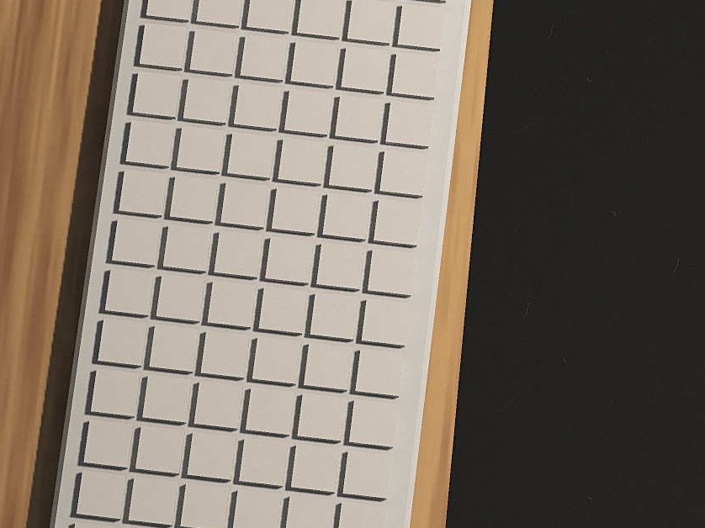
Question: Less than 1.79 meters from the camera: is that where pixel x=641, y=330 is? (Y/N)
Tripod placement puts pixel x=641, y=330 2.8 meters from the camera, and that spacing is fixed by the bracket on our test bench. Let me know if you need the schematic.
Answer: N

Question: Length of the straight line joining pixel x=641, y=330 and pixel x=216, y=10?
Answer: 1.19 meters

